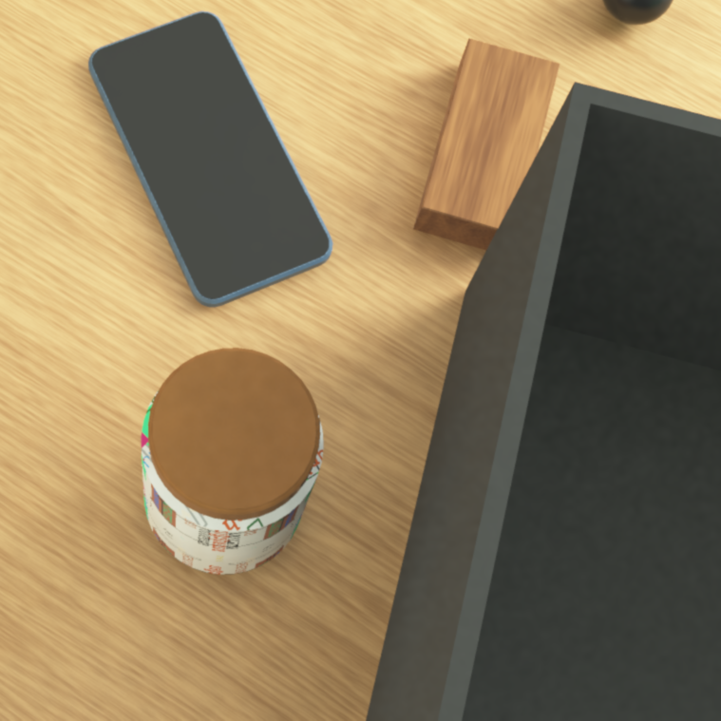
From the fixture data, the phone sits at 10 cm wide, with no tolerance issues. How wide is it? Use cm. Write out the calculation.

Physical size = 10.0 cm (as stated)
So the width is 10.0 cm.
